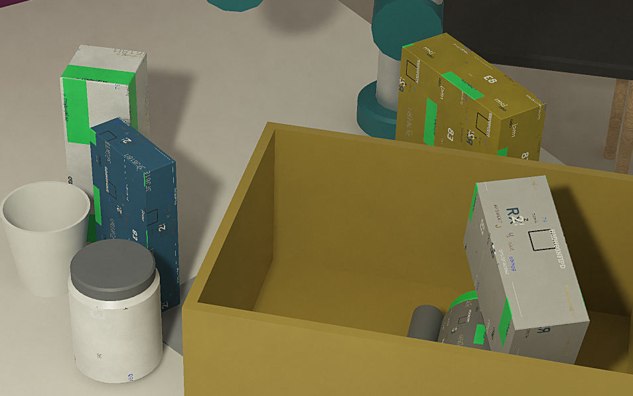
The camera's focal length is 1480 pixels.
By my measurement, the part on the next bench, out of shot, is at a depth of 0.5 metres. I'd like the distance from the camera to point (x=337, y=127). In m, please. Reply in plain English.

Its depth is about 1.8 metres.

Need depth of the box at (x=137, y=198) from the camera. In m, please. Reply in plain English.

That's 1.43 metres.

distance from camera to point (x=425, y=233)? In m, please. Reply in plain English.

I'd say 1.52 metres.

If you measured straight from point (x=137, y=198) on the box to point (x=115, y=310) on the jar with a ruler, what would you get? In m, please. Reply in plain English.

Looks like 0.12 metres.

